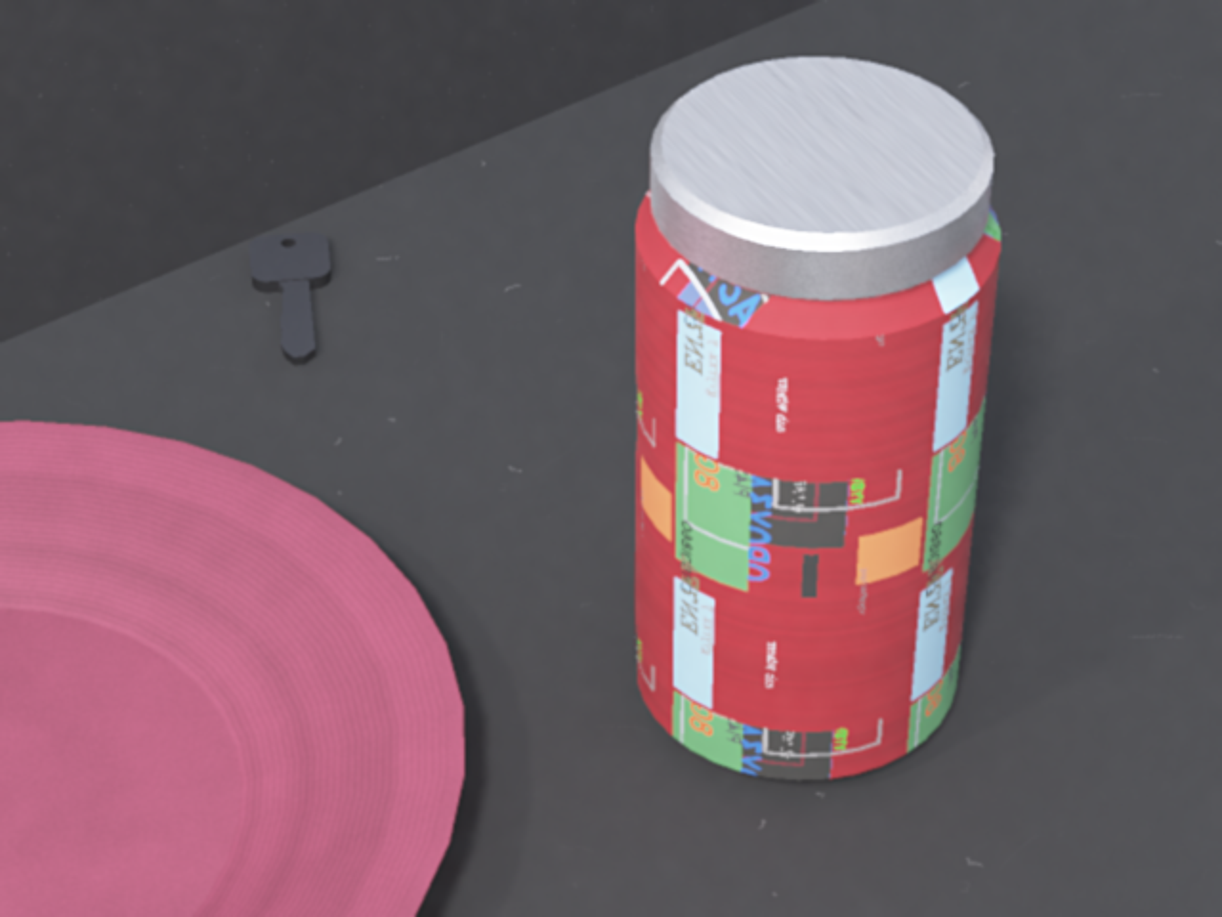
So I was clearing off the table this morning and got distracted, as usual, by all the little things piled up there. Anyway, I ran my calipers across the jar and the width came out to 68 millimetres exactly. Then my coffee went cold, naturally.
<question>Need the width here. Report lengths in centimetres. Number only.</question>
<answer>6.8</answer>
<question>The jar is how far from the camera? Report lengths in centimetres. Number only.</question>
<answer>53.4</answer>
